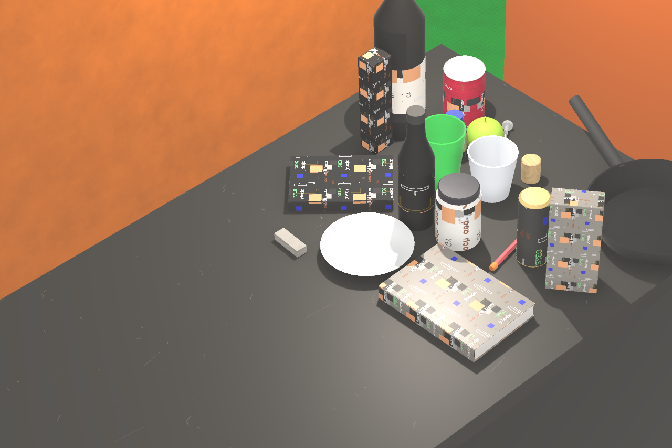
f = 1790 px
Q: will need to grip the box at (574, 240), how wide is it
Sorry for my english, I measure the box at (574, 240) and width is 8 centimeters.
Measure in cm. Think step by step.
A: Real span = 8.0 cm, as given
No estimate is needed, so the answer is 8.0 cm.
